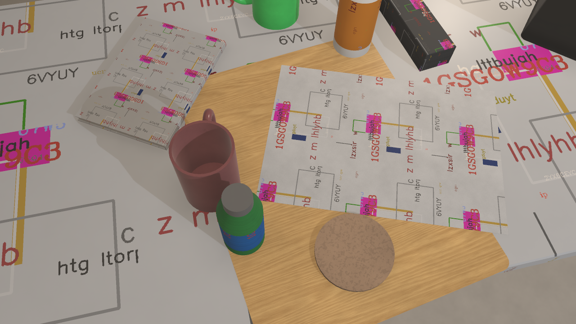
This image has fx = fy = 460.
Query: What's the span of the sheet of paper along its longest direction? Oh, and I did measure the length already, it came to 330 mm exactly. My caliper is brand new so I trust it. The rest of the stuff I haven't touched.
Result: 330 mm
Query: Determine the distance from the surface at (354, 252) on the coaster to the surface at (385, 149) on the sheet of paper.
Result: 162 mm
